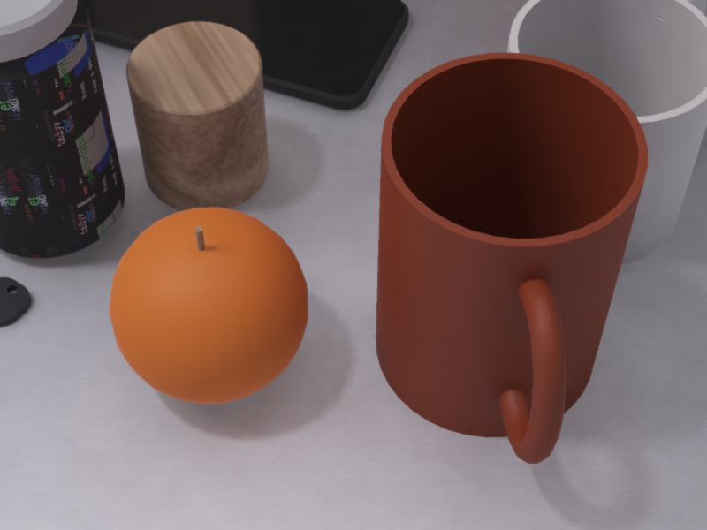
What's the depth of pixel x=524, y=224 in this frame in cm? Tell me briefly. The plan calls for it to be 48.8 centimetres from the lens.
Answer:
48.7 centimetres.
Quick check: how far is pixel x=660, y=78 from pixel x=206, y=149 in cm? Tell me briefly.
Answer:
~18.5 centimetres
